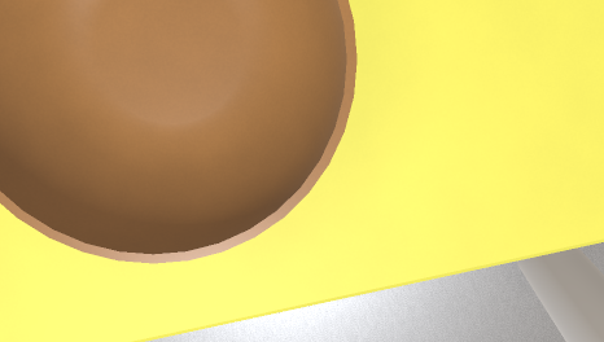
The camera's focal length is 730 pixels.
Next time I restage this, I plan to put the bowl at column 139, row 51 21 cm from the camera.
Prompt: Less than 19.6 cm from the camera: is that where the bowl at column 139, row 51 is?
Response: no

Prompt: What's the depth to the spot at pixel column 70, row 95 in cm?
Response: 25

